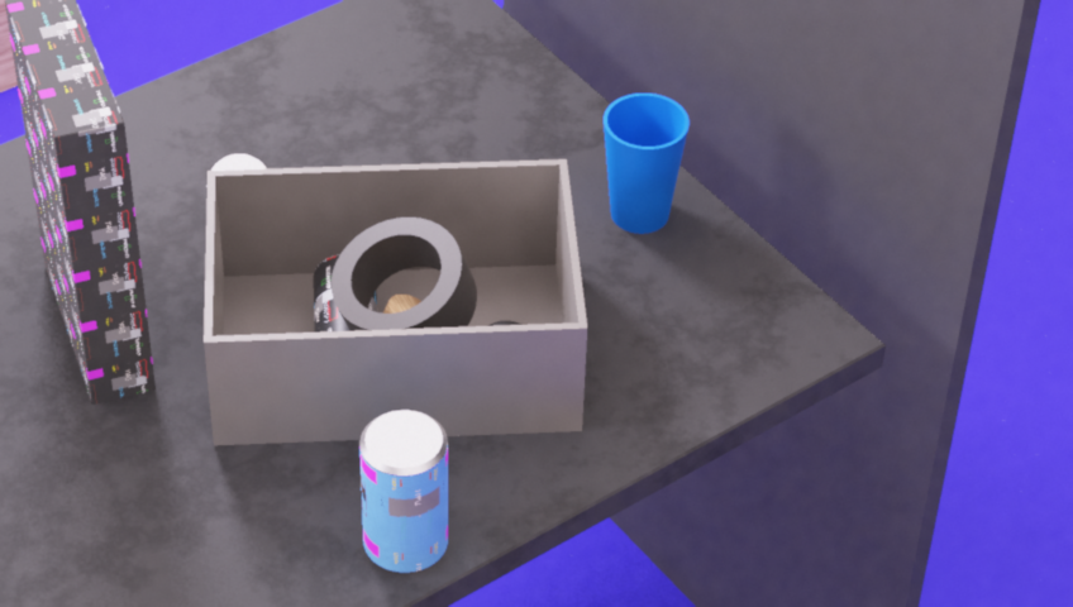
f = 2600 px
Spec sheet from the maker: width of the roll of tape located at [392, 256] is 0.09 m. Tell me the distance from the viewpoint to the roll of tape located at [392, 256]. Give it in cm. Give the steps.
Physical size: about 9.0 cm (your figure)
Opposite edges: (332, 276), (470, 271)
Size in pixels = sqrt((470 - 332)^2 + (276 - 271)^2) = 138 px
Distance from the camera = focal length * physical size / size in pixels = 2600 * 9.0 / 138 = 169.6 cm
